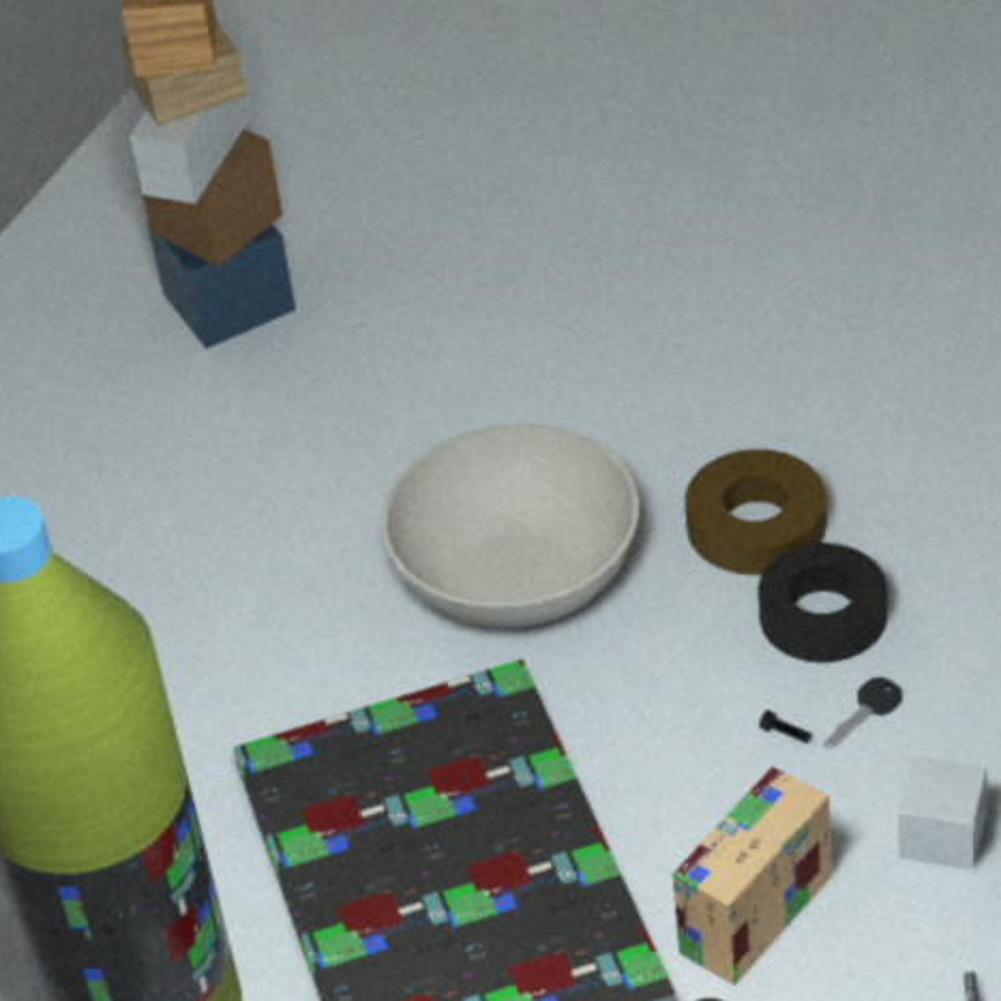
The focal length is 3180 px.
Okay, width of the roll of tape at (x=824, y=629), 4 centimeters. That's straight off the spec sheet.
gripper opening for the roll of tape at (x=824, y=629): 4 centimeters.
